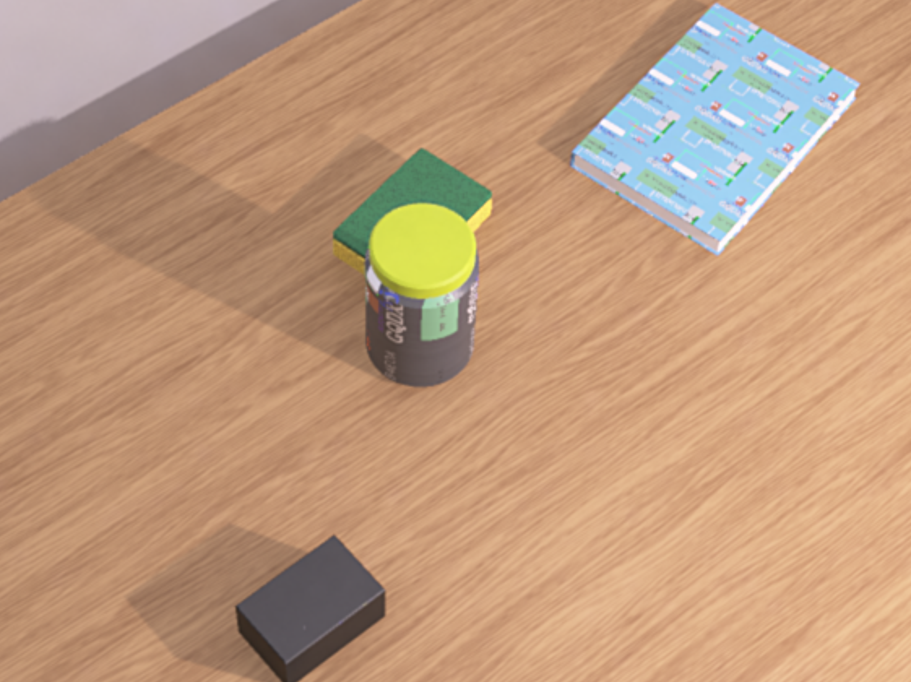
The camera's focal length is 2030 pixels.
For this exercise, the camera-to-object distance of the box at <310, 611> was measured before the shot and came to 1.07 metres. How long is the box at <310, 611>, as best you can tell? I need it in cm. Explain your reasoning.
Distance from the camera ~ 107.0 cm (as stated)
Edge pixels: (256, 651), (366, 569)
Size in pixels = sqrt((366 - 256)**2 + (651 - 569)**2) = 137 px
Real size = distance from the camera * size in pixels / focal length = 107.0 * 137 / 2030 = 7.2 cm
